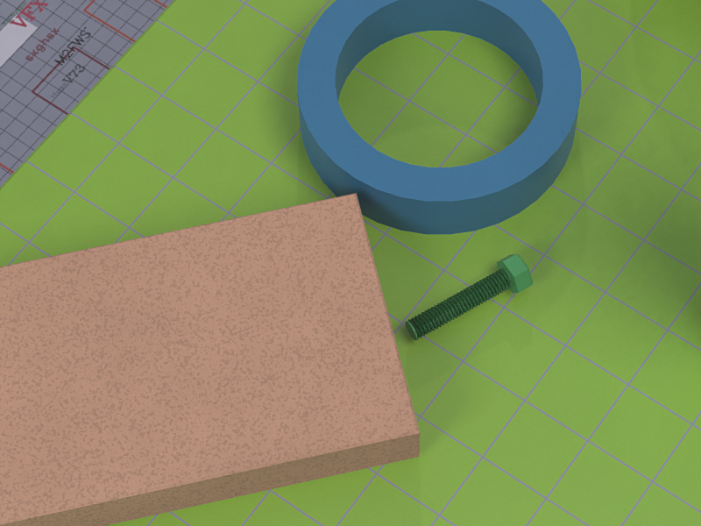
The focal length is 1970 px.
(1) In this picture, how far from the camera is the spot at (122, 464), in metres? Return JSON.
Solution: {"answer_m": 0.653}
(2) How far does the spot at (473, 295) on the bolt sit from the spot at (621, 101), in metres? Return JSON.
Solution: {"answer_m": 0.105}
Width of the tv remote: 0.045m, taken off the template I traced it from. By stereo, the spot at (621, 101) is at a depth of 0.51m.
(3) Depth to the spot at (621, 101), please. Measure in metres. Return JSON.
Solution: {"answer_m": 0.51}
